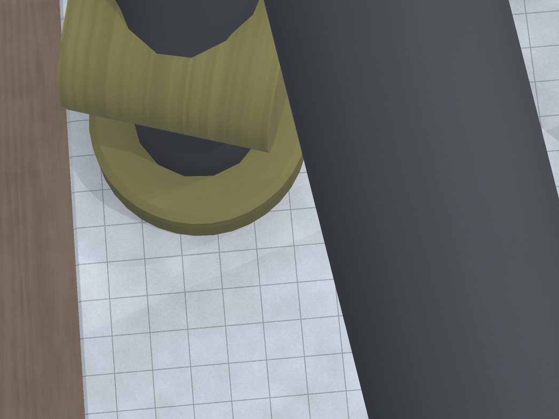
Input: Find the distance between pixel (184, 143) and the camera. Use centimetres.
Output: The camera sees pixel (184, 143) at a depth of 80.5 centimeters.
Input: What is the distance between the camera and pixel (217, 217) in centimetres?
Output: Pixel (217, 217) is at a depth of 86 centimeters.
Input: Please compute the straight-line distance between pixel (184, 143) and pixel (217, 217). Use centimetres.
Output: Taking depth into account, pixel (184, 143) and pixel (217, 217) are 6.7 centimeters apart.
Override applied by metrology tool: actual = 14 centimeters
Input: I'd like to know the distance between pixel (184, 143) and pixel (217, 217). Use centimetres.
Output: In the real scene, pixel (184, 143) and pixel (217, 217) are separated by 14 centimeters, point to point.
